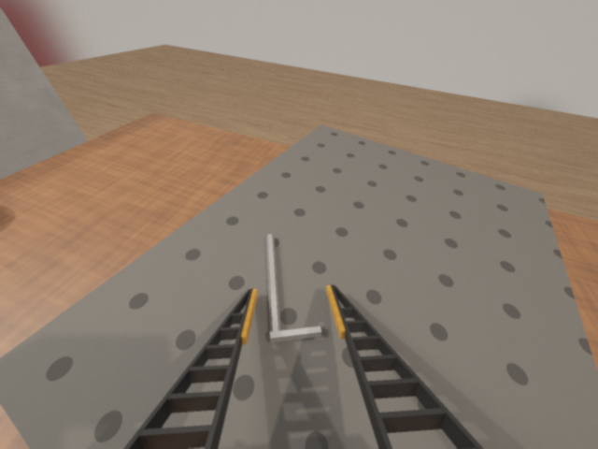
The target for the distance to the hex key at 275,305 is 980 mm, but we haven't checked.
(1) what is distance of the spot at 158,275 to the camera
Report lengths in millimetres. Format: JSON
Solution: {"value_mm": 150}
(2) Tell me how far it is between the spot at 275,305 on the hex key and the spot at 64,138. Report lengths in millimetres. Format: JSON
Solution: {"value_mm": 547}
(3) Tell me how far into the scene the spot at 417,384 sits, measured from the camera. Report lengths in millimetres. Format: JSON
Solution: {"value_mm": 80}
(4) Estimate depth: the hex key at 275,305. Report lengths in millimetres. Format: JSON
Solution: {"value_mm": 136}
